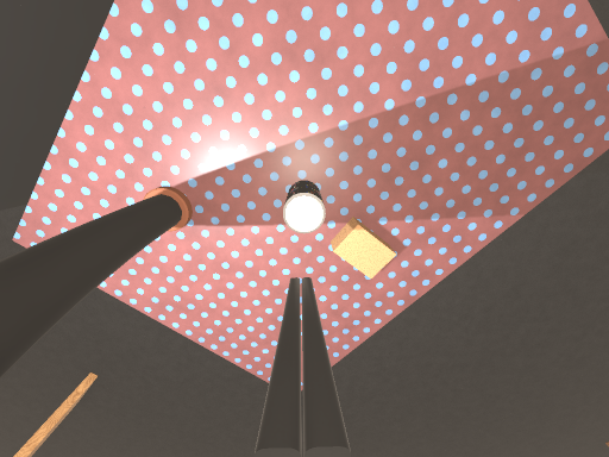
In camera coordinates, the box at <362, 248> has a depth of 44.6 cm.
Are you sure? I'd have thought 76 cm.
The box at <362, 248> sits 44.6 cm from the camera.
